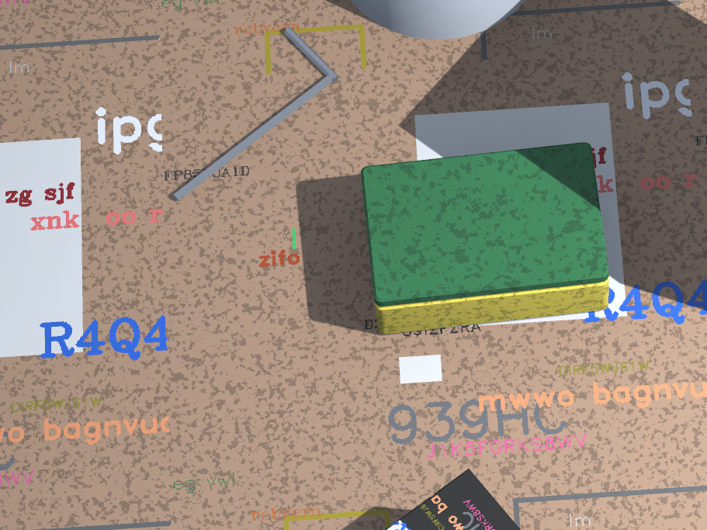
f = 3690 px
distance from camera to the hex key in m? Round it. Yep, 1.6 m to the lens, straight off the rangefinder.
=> 1.6 m
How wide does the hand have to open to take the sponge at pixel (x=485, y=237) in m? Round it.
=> Approximately 0.1 m
